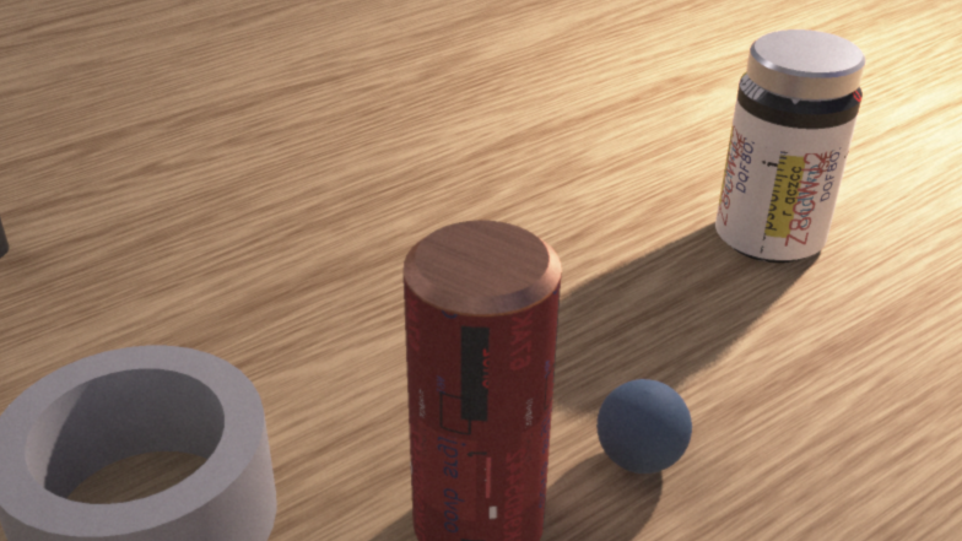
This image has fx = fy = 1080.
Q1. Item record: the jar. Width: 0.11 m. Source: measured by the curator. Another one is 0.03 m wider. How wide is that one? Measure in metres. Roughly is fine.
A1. 0.14 m

